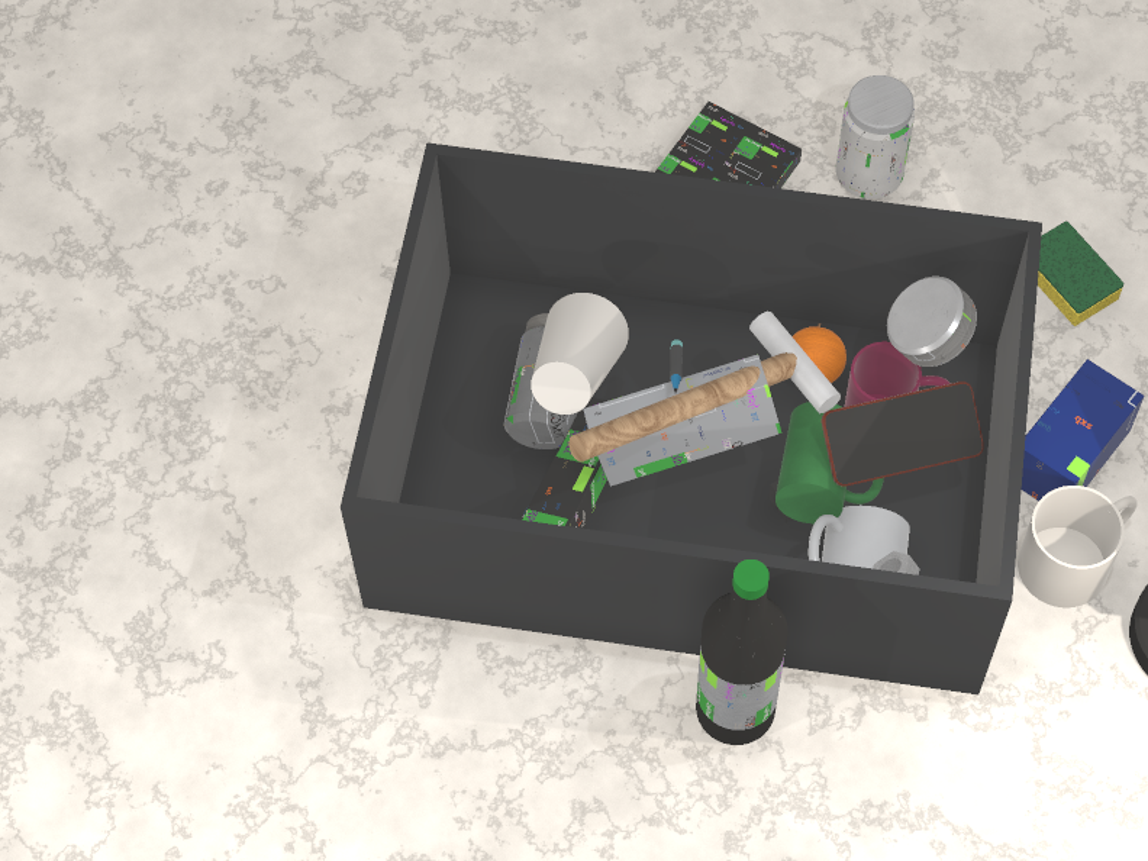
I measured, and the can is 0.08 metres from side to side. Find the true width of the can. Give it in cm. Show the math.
Actual size ≈ 8.0 cm (from the question)
No estimate is needed, so the answer is 8.0 cm.
